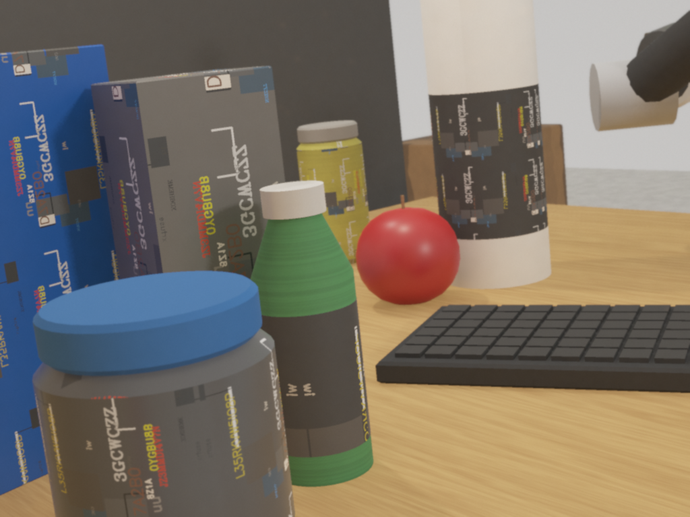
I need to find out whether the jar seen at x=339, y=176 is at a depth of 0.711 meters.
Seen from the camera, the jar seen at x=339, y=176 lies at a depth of 0.973 meters.
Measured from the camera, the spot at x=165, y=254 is 0.517 meters away.
